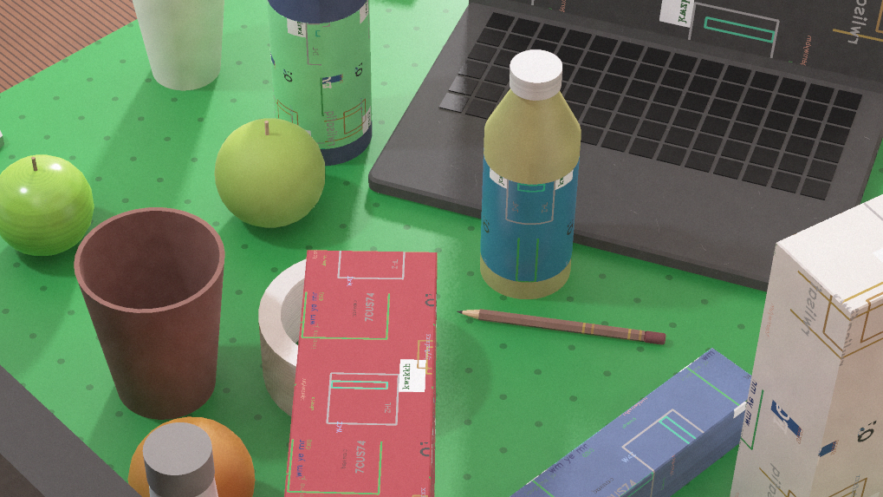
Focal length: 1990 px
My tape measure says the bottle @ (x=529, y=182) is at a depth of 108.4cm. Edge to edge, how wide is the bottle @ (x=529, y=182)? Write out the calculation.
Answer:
Distance from the camera = 108.4 cm, as given
Endpoints: (483, 172), (577, 176)
Size in pixels = √((577 − 483)² + (176 − 172)²) = 94 px
True size = distance from the camera × size in pixels / focal length = 108.4 × 94 / 1990 = 5.1 cm
